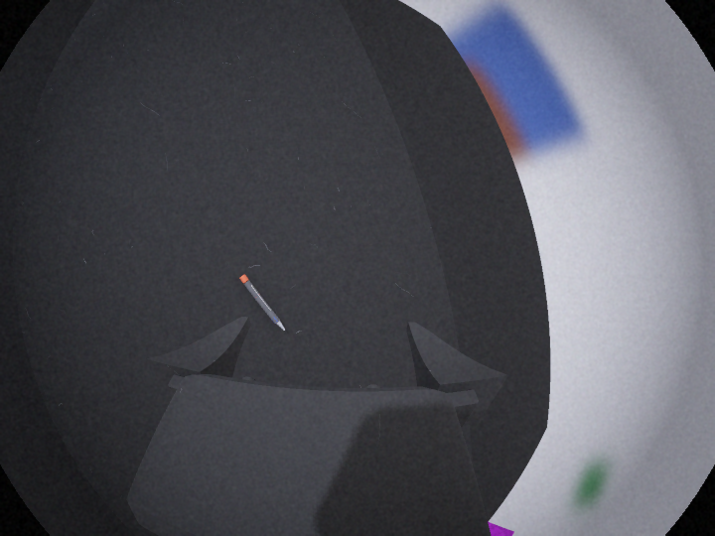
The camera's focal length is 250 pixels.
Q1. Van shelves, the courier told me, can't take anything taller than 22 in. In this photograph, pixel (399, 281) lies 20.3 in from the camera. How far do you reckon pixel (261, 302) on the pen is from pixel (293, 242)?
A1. 4.3 in

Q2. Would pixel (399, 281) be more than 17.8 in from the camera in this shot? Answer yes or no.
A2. Yes.

